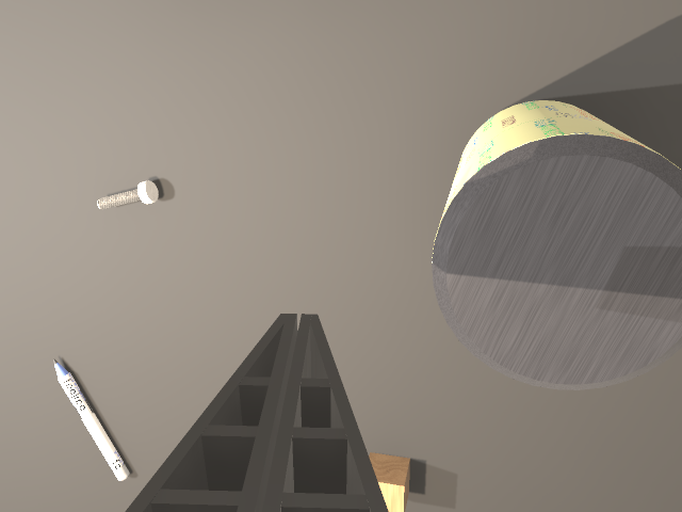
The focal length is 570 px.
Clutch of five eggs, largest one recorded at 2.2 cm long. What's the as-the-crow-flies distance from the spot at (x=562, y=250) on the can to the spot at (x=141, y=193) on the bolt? 21.6 cm
